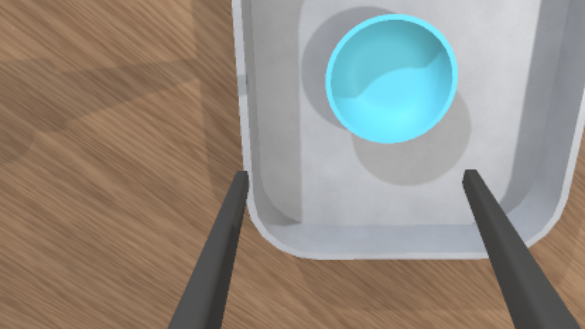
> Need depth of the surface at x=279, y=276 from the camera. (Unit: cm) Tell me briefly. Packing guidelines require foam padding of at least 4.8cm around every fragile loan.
The distance from the camera to the surface at x=279, y=276 is 33.1cm.
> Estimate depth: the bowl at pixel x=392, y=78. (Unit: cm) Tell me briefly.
The bowl at pixel x=392, y=78 has a depth from the camera of 25.5cm.
